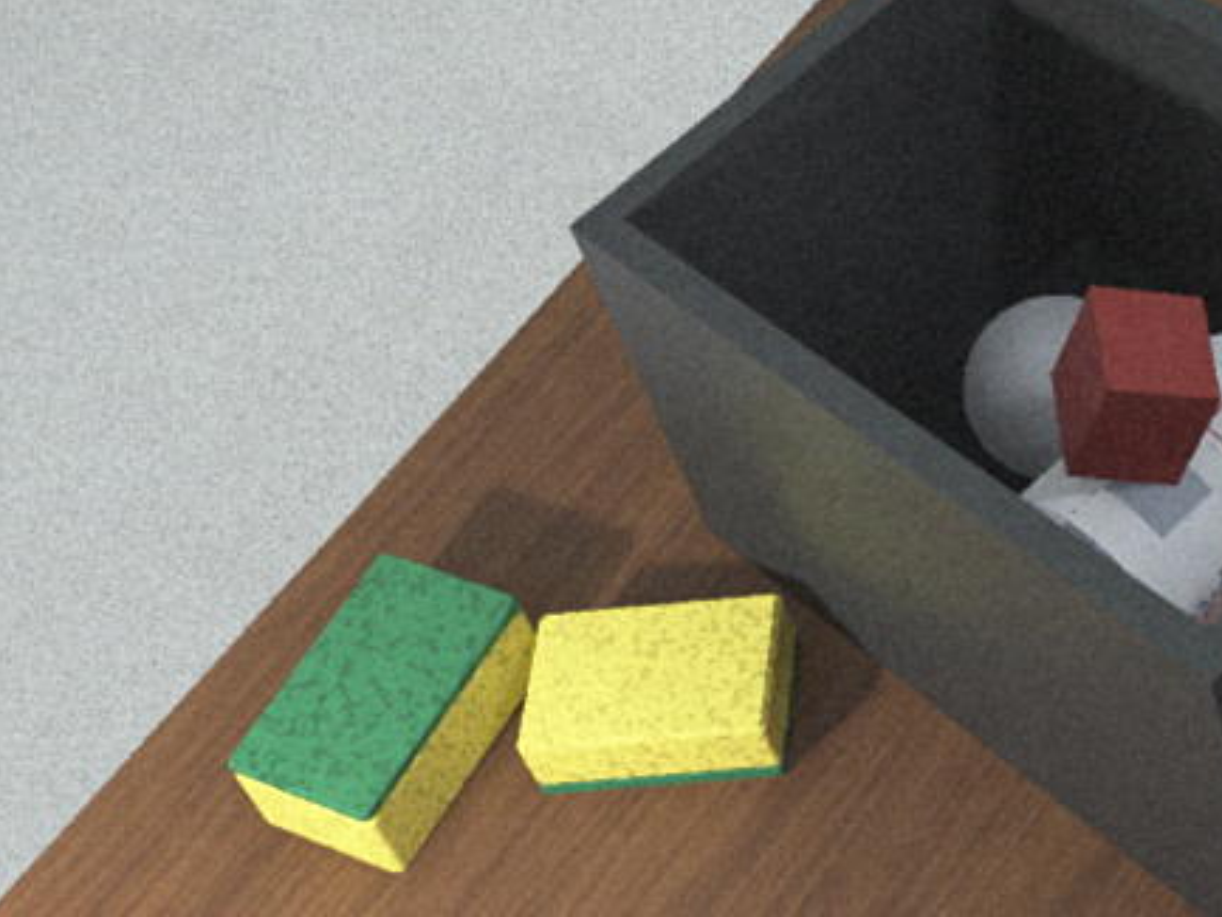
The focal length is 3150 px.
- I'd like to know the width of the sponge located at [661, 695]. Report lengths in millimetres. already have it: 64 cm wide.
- About 64 millimeters, going by the photo. Is 64 cm a typo?
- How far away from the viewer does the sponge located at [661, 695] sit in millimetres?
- 1090 millimeters
